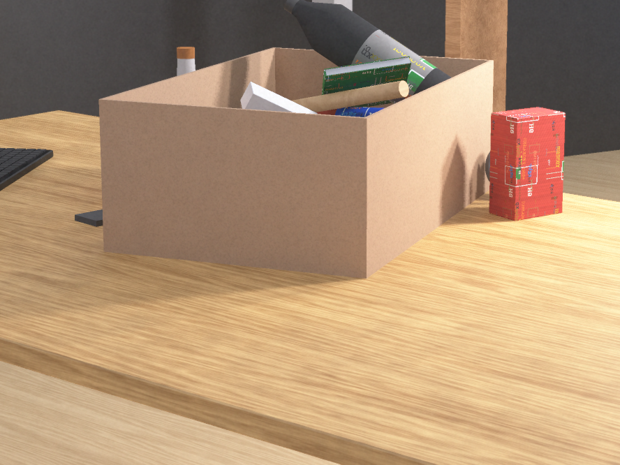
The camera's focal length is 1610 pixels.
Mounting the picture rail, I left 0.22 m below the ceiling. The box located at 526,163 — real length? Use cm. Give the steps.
Depth ≈ 252.0 cm
Endpoints: (525, 219), (528, 108)
Span in pixels = √((528 - 525)² + (219 - 108)²) = 111 px
Real span = depth × span in pixels / focal length = 252.0 × 111 / 1610 = 17.4 cm
